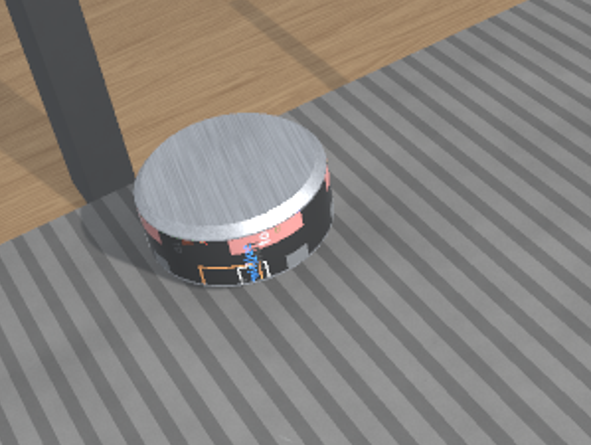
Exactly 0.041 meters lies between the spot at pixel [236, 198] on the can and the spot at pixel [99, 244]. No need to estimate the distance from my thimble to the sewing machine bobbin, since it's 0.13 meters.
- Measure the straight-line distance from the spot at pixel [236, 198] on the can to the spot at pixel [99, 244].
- 0.041 meters.
